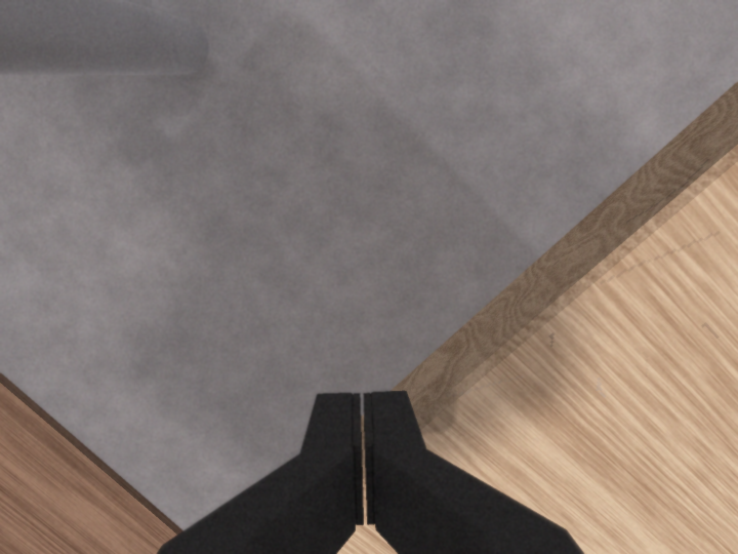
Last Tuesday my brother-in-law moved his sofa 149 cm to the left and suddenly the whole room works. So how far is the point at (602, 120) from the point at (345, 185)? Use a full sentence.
Going straight from the point at (602, 120) to the point at (345, 185) covers 47.9 cm.
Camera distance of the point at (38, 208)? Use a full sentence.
The distance from the camera to the point at (38, 208) is 104.8 cm.
